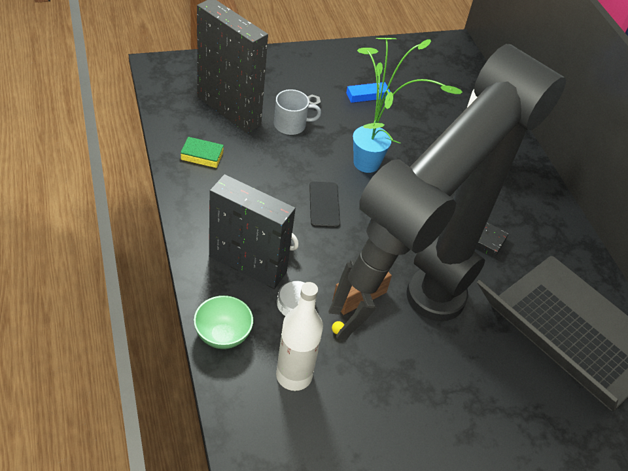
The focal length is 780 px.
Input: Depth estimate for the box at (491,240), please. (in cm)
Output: 190 cm
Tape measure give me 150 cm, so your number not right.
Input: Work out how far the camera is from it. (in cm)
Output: 150 cm
